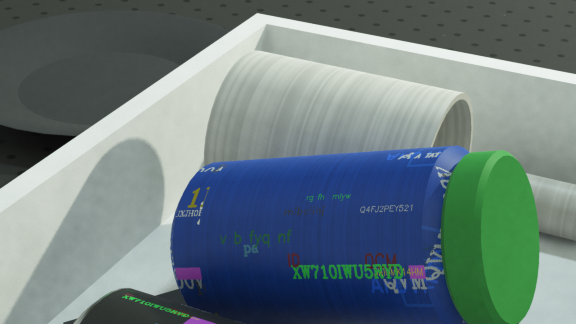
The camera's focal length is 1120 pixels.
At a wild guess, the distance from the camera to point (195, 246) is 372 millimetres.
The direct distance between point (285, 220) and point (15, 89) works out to 374 millimetres.
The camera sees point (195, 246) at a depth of 442 millimetres.
